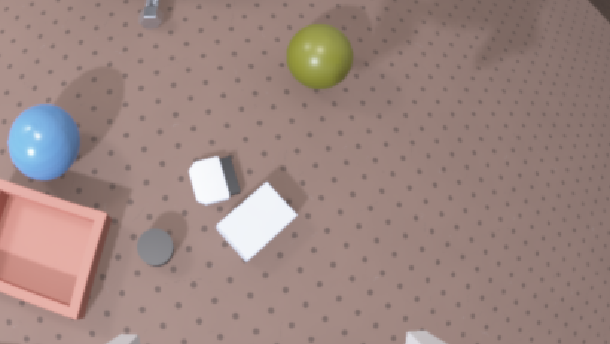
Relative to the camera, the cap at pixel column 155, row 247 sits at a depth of 0.294 meters.
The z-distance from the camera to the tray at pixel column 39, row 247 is 0.281 meters.
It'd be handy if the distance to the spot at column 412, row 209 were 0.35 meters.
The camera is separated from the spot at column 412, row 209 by 0.37 meters.
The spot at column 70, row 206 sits 0.28 meters from the camera.
